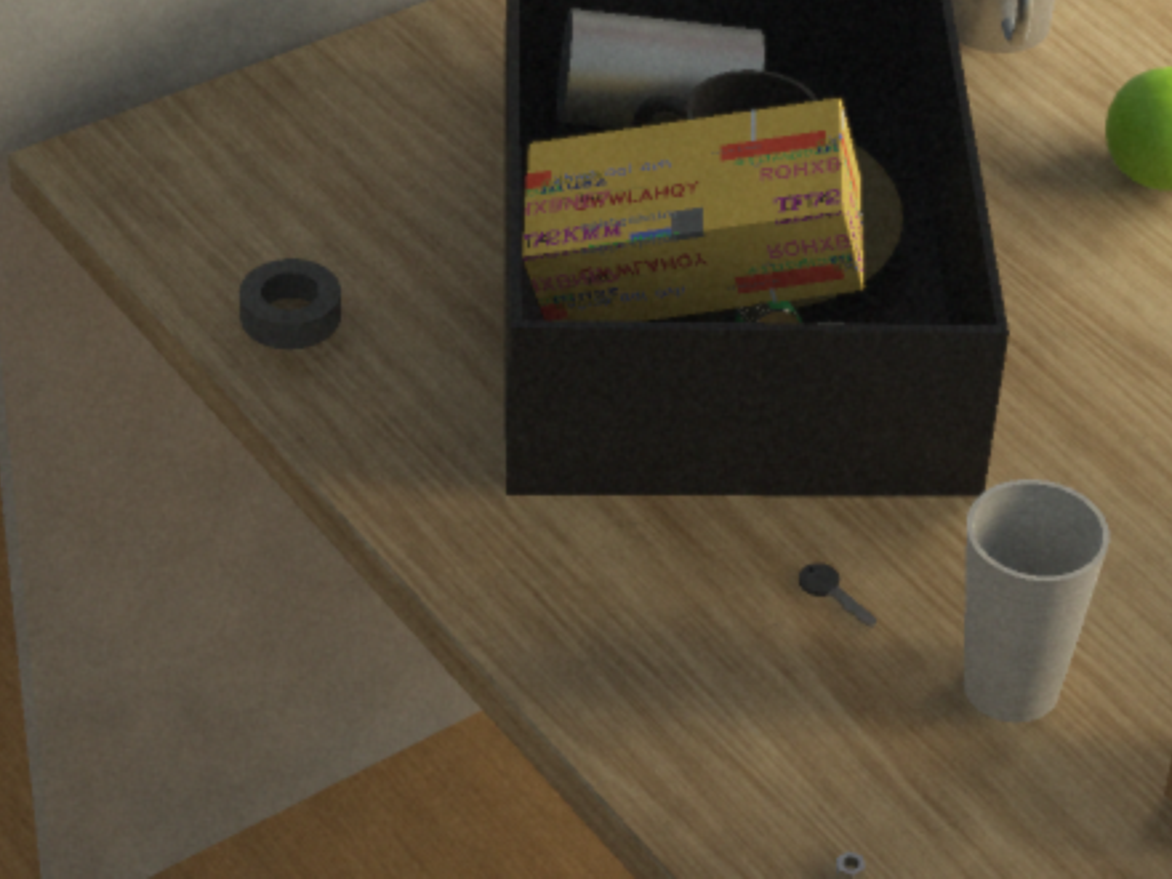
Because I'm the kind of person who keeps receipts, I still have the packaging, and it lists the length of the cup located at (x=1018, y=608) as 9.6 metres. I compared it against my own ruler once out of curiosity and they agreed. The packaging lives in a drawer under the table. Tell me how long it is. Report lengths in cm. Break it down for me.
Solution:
9.6 metres can't be right, so I'll go by the picture.
Distance from the camera: about 171.0 cm
Endpoints: (1029, 721), (1039, 482)
Apparent size = sqrt((1039 - 1029)^2 + (721 - 482)^2) = 239 px
Focal length: about 3380 px
True size = distance from the camera * apparent size / focal length = 171.0 * 239 / 3380 = 12.1 cm
